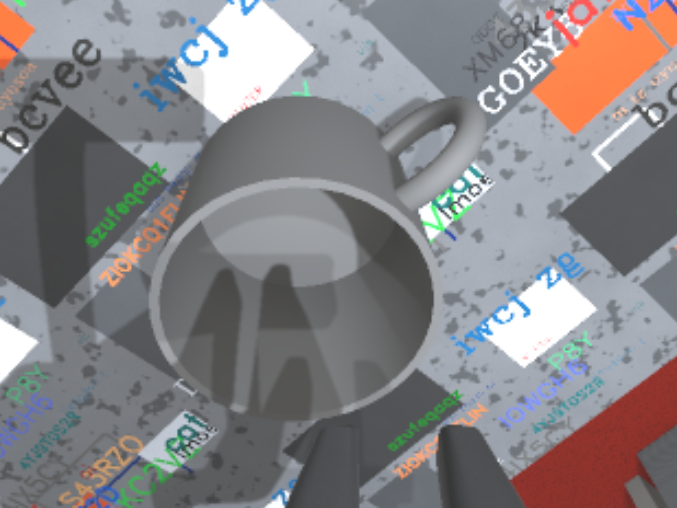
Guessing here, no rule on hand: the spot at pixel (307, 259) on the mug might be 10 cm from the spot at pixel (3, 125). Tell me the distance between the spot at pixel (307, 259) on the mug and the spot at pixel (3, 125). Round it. 13 cm
